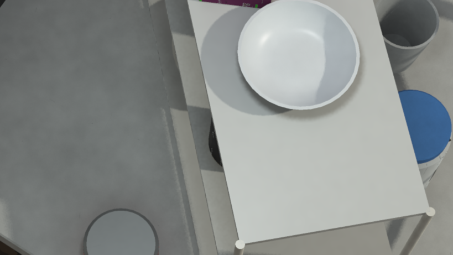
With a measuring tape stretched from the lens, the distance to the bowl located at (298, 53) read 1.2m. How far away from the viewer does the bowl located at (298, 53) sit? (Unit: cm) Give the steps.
Distance: about 120.0 cm, as given
There's nothing to calculate: the depth is 120.0 cm.
